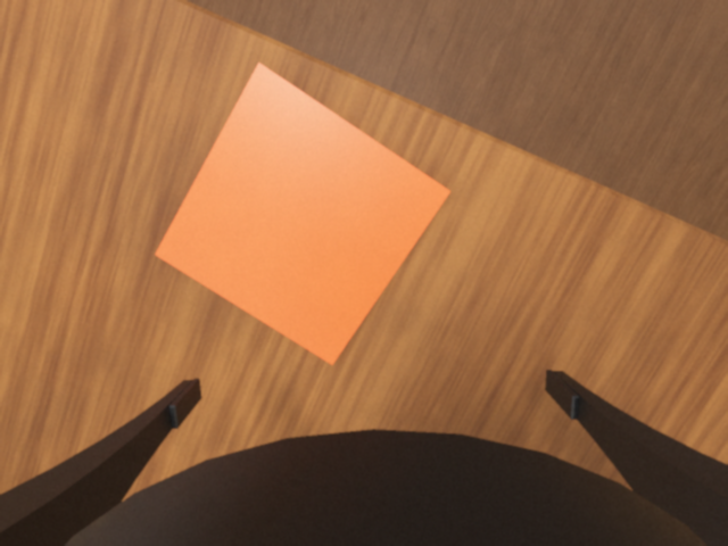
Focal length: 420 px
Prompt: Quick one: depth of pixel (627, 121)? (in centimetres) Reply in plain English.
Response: The camera is separated from pixel (627, 121) by 91.8 centimetres.

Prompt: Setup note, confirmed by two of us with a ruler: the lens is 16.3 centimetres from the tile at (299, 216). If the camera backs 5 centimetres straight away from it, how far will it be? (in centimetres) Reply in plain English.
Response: That comes to 21.3 centimetres.

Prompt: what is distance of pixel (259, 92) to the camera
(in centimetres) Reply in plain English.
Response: The camera is separated from pixel (259, 92) by 15.5 centimetres.

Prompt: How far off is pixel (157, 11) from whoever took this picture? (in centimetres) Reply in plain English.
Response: Pixel (157, 11) has a depth from the camera of 15.3 centimetres.

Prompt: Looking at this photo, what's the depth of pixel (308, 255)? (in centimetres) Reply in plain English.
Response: Relative to the camera, pixel (308, 255) sits at a depth of 16.6 centimetres.

